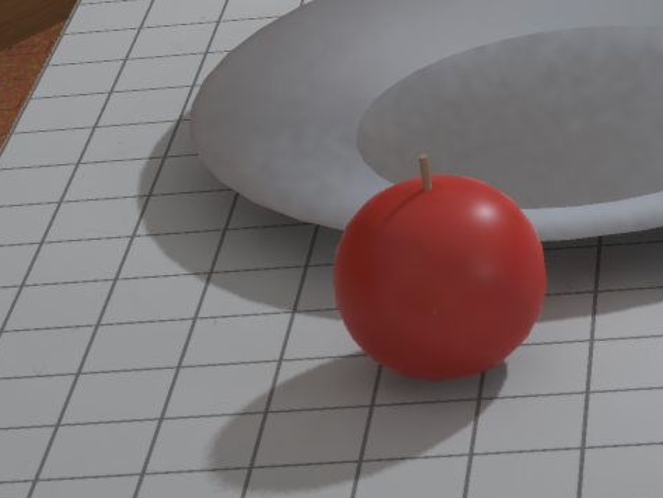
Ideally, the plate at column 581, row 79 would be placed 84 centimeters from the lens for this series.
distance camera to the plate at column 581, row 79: 102.4 centimeters
